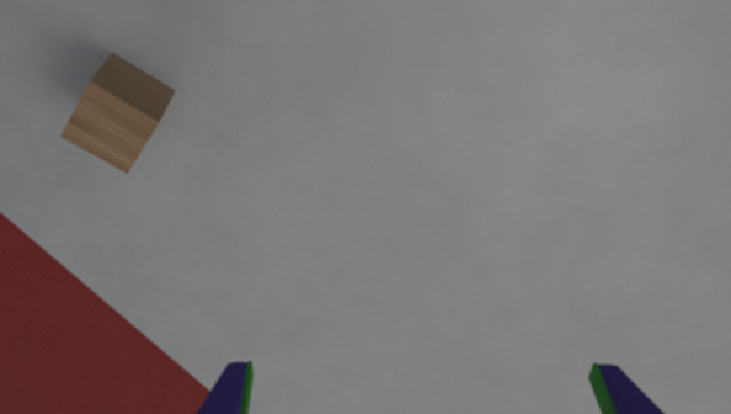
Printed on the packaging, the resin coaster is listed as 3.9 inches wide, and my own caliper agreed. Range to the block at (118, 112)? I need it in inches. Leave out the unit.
14.8

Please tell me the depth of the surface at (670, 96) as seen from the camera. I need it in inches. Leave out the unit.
16.8

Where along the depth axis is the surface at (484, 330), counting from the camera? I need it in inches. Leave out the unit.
21.4

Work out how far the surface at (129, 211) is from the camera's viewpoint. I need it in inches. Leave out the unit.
18.4

